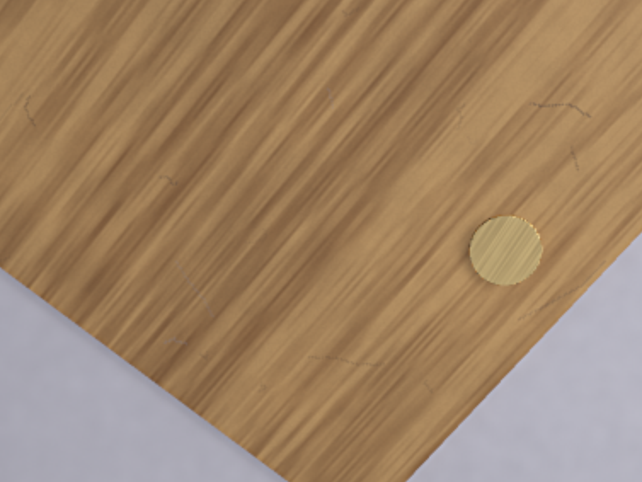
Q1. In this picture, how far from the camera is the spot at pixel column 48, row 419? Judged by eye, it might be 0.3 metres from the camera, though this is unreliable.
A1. 0.39 metres.

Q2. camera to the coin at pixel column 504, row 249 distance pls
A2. 0.36 metres.

